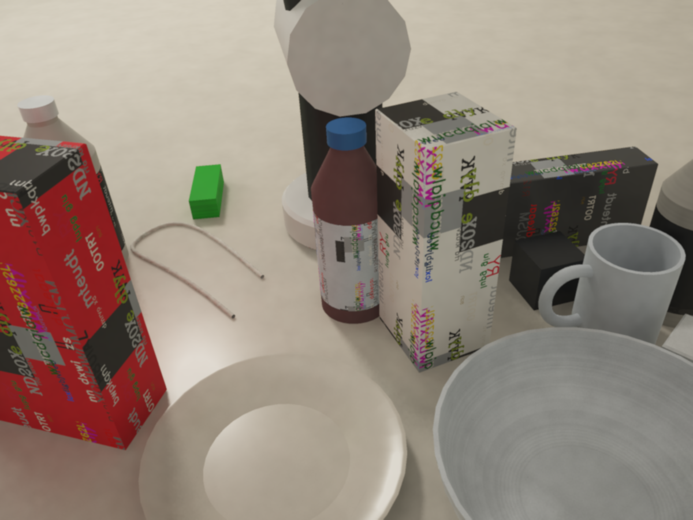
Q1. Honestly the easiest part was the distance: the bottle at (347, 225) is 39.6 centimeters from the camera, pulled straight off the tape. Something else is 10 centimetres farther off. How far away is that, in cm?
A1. 49.6

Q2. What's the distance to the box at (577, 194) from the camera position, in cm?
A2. 47.8

